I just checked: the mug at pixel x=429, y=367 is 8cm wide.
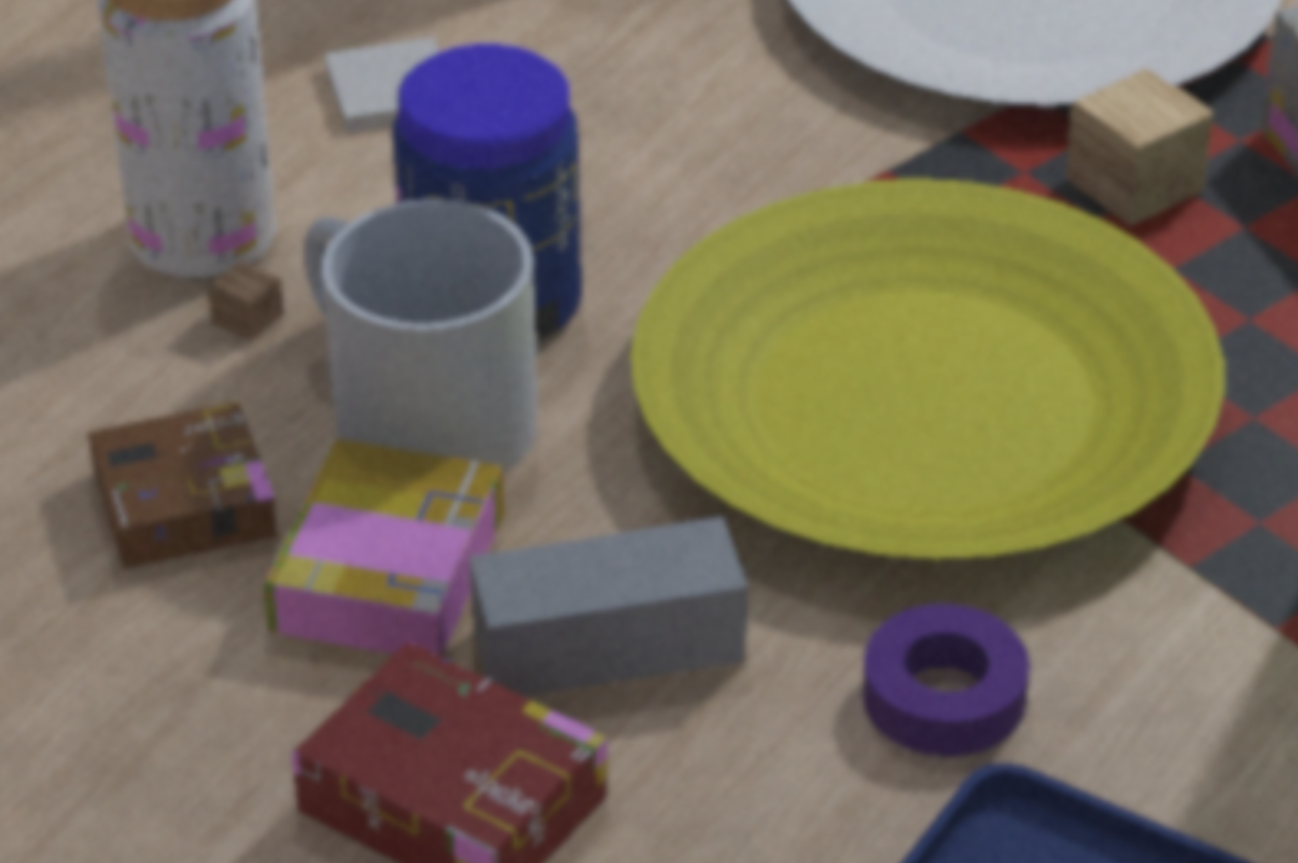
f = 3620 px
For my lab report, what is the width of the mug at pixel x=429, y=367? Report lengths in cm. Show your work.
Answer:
Physical span ≈ 8.0 cm, as given
So the width is 8.0 cm.
